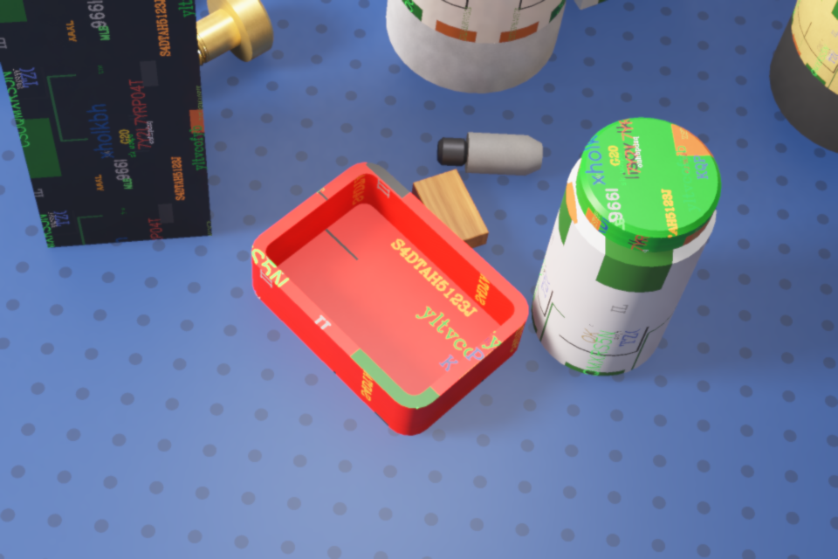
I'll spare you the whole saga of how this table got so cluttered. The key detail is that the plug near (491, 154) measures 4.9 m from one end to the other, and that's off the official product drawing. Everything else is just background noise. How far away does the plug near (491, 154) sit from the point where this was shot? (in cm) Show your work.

4.9 m can't be right, so I'll go by the picture.
Actual size ≈ 4.9 cm
Opposite edges: (438, 151), (541, 156)
Size in the image = √((541 - 438)² + (156 - 151)²) = 103 px
Focal length ≈ 1540 px
Depth = focal length · actual size / size in the image = 1540 · 4.9 / 103 = 73.3 cm
